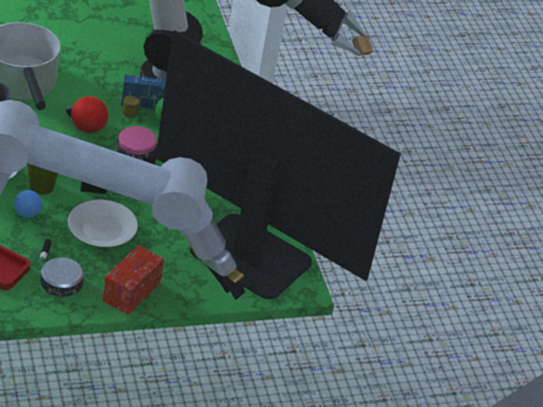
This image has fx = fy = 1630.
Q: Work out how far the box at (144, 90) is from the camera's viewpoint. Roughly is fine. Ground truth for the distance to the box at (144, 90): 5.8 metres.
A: 5.8 metres.
